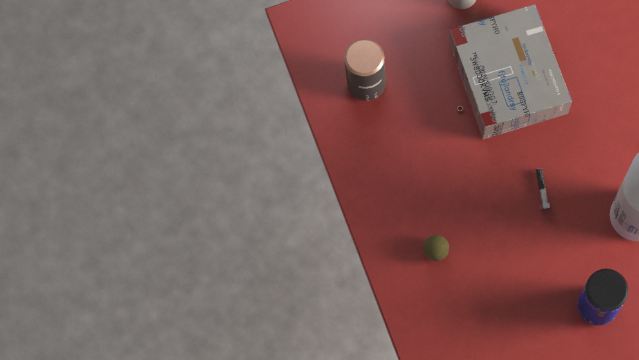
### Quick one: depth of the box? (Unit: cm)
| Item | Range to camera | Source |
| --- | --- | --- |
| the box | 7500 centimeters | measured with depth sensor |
About 234 centimeters, going by the photo. Is 7500 centimeters a typo?

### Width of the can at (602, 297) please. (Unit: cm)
6 centimeters.

